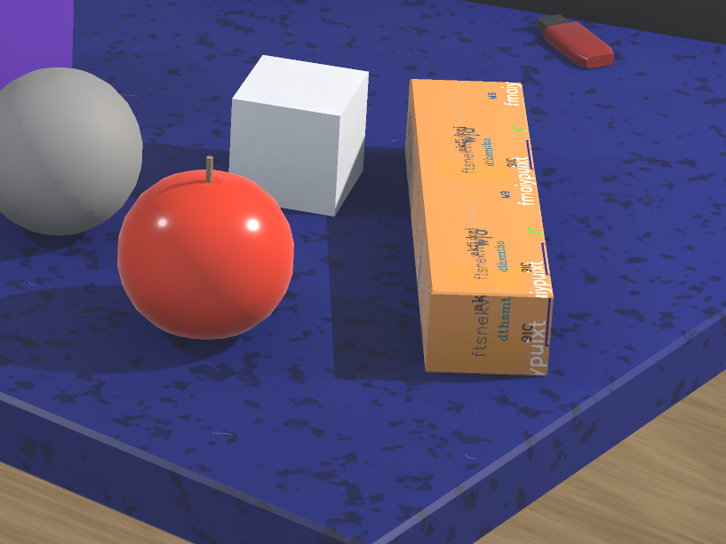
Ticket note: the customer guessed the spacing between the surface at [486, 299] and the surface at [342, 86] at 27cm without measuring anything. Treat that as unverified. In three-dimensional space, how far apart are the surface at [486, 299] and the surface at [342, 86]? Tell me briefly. approx 17cm
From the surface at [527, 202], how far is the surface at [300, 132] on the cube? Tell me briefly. Straight line: 10cm.
